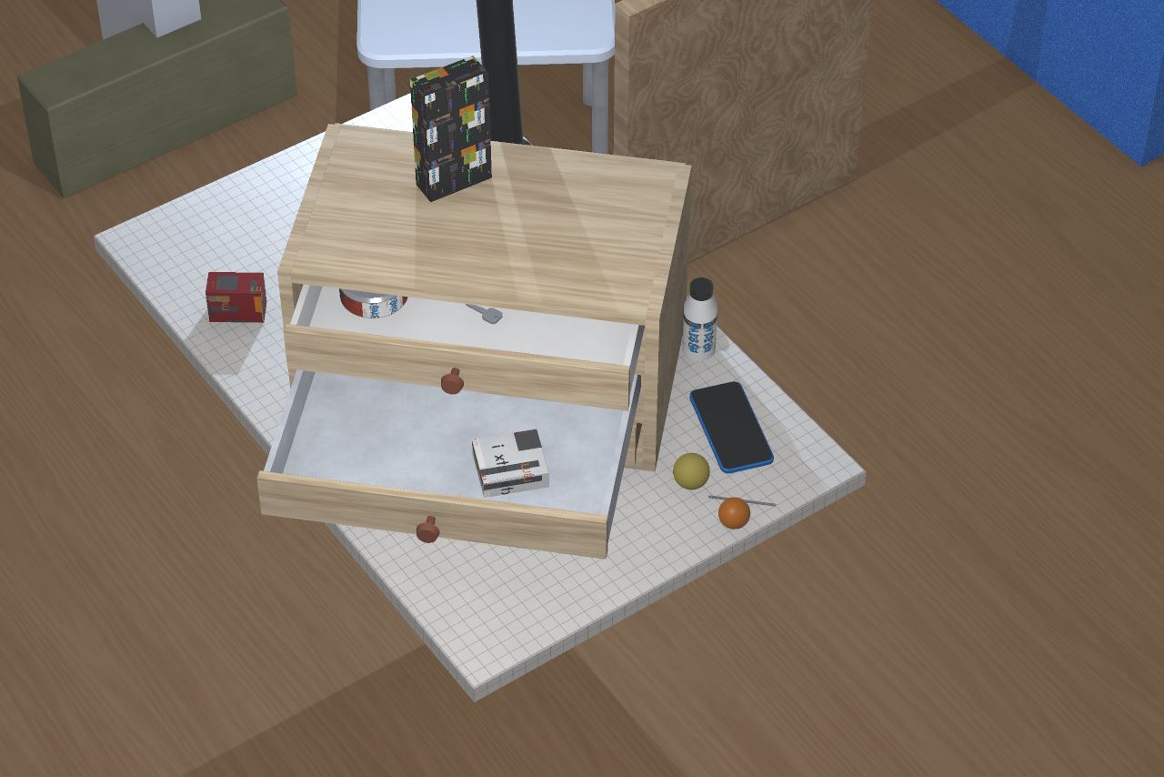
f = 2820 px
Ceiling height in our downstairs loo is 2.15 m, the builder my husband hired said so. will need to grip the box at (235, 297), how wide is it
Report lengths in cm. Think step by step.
Depth ≈ 369.7 cm
Edges: (206, 297), (265, 297)
Span in pixels = 265 - 206 = 59 px
True span = depth × span in pixels / focal length = 369.7 × 59 / 2820 = 7.7 cm
